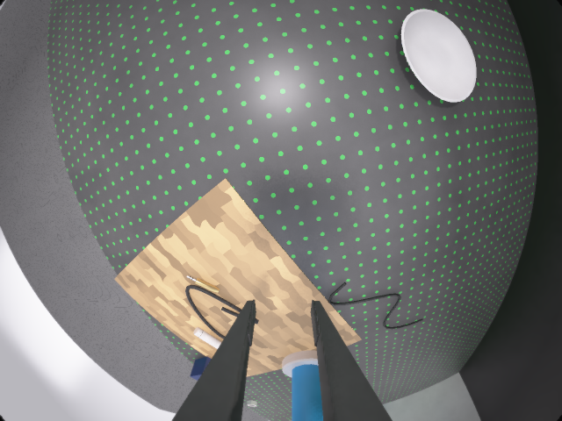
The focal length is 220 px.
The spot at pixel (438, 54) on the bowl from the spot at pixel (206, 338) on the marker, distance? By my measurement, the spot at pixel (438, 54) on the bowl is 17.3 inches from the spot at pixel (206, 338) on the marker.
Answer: In the real scene, the spot at pixel (438, 54) on the bowl and the spot at pixel (206, 338) on the marker are separated by 17.3 inches, point to point.
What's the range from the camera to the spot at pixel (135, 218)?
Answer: The distance from the camera to the spot at pixel (135, 218) is 8 inches.
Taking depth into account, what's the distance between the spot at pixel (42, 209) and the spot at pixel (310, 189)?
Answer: As the crow flies, the spot at pixel (42, 209) to the spot at pixel (310, 189) is 83.6 inches.
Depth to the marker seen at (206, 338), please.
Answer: The depth of the marker seen at (206, 338) is 10.2 inches.
